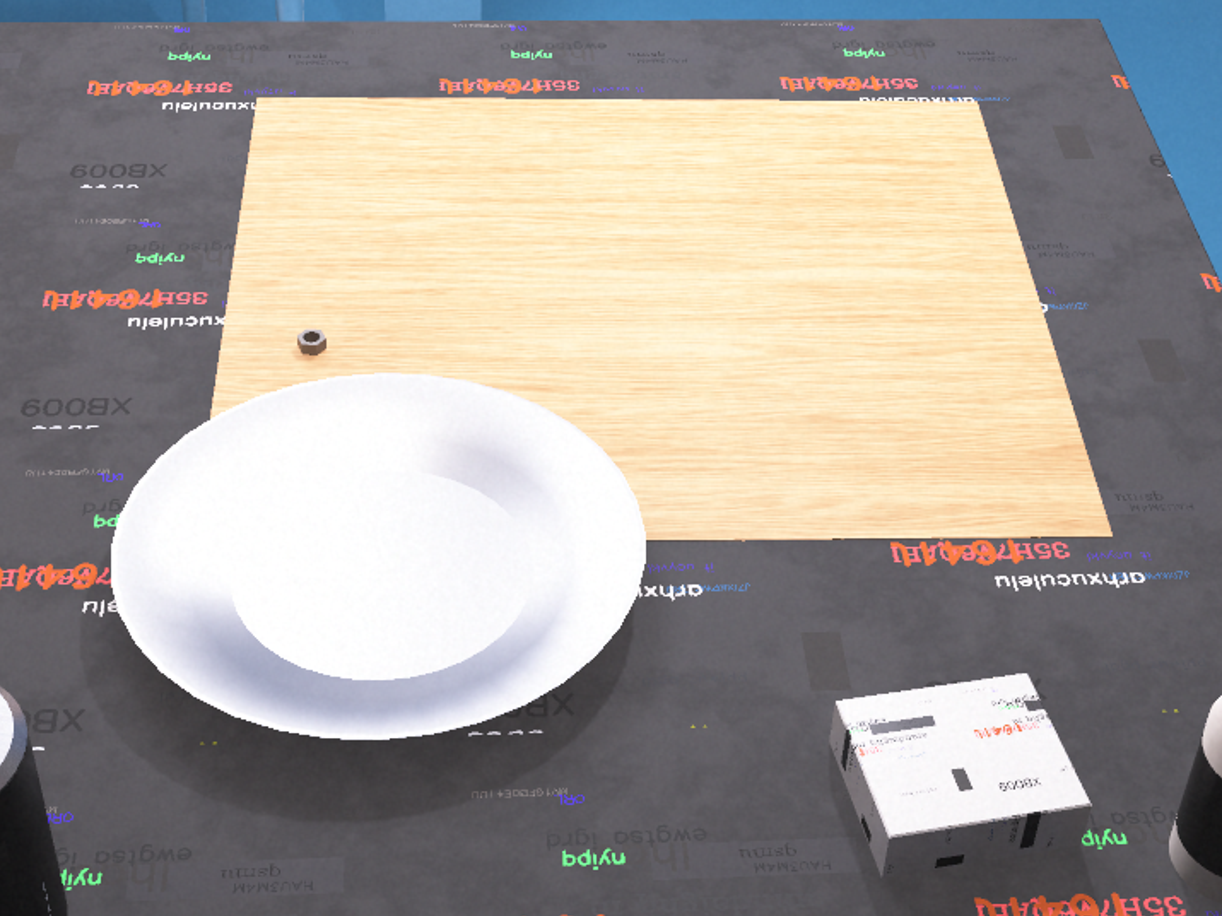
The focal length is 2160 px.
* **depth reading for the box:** 87 centimetres
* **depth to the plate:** 98 centimetres
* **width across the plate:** 23 centimetres
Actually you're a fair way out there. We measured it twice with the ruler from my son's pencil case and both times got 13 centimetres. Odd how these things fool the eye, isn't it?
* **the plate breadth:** 13 centimetres
